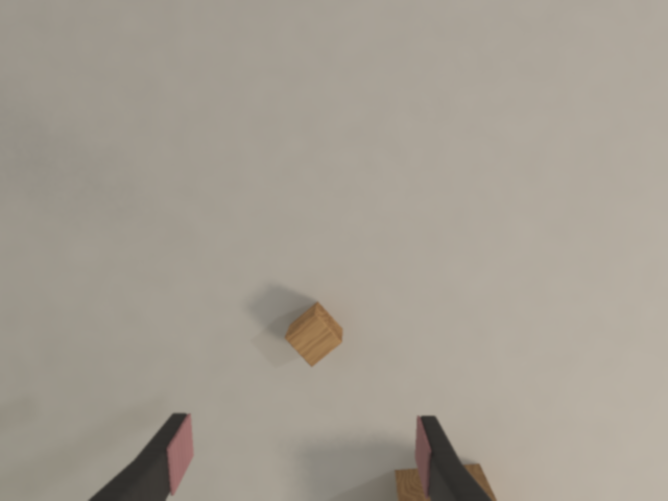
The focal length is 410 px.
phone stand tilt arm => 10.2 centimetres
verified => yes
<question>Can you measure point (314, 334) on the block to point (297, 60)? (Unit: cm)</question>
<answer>15.1 centimetres.</answer>
